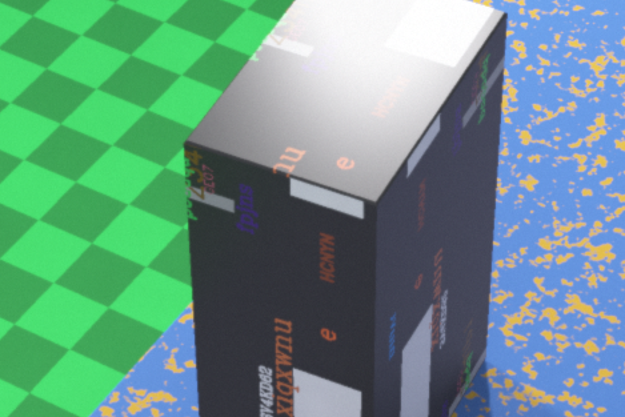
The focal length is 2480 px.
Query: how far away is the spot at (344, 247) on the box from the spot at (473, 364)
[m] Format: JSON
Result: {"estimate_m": 0.154}
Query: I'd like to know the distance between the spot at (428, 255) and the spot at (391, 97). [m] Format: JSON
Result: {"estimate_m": 0.058}
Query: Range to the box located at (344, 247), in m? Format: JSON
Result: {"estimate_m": 0.73}
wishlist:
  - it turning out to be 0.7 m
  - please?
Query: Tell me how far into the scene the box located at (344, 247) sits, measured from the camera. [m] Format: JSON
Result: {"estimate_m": 0.73}
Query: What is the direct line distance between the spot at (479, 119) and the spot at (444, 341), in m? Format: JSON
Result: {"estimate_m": 0.085}
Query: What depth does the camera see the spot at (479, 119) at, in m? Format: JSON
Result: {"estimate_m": 0.782}
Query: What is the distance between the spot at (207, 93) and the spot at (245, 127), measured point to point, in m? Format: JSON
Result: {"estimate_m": 1.201}
